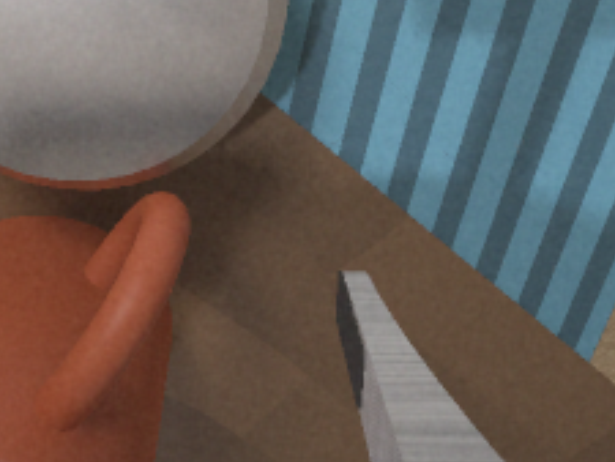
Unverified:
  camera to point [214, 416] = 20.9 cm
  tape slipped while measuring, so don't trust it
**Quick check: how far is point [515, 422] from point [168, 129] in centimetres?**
15.2

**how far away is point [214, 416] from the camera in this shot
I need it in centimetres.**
21.4

